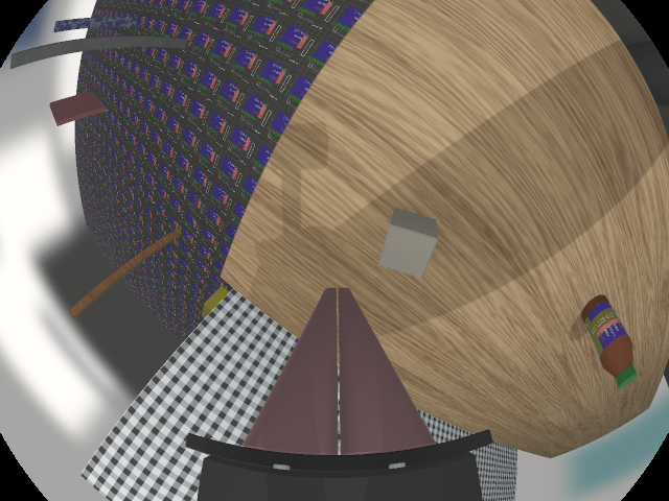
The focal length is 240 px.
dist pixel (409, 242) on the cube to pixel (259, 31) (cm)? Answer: 132.5 centimetres.
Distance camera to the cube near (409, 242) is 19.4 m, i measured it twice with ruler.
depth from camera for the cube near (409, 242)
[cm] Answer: Roughly 19.4 centimetres. The 19.4 m figure must have the wrong number or unit.
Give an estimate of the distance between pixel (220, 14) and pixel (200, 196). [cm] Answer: 124.6 centimetres.
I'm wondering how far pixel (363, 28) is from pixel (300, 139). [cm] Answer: 12.9 centimetres.
